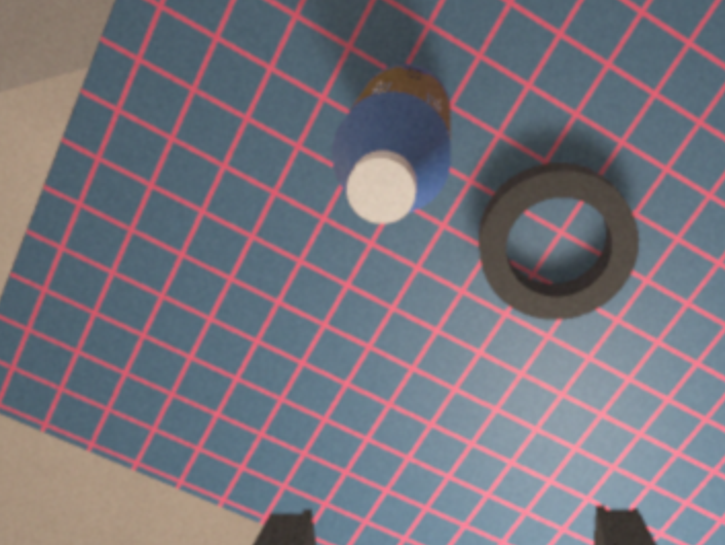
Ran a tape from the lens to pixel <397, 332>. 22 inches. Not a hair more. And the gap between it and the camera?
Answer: 22 inches
